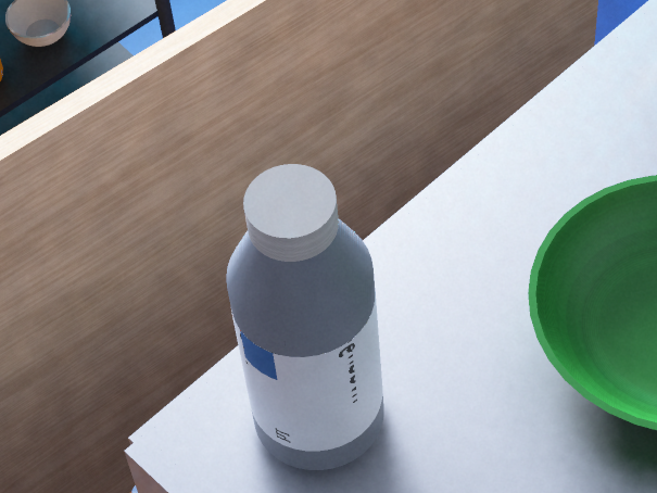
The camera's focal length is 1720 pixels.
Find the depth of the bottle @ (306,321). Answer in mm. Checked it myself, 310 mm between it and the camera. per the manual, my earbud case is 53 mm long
310 mm
